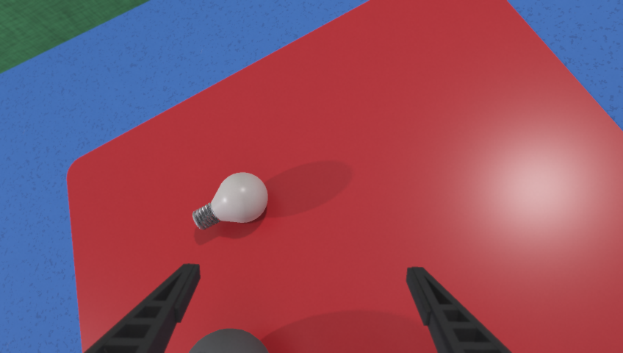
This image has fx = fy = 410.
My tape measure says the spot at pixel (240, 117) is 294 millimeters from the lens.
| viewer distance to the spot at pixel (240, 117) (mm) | 294 |
